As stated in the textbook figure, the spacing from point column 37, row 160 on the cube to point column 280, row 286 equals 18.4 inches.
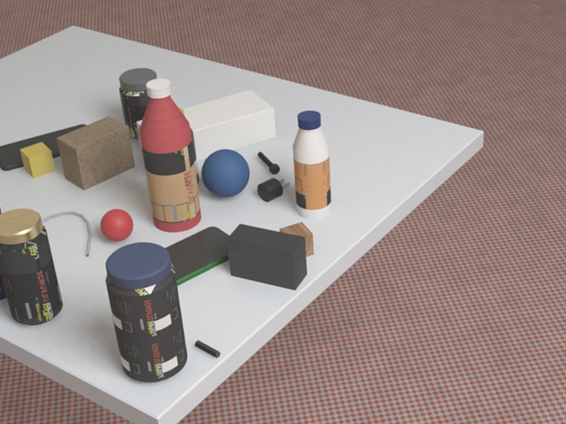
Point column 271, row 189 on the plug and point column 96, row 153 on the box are 10.3 inches apart.
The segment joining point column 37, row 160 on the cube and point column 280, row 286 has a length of 18.4 inches.
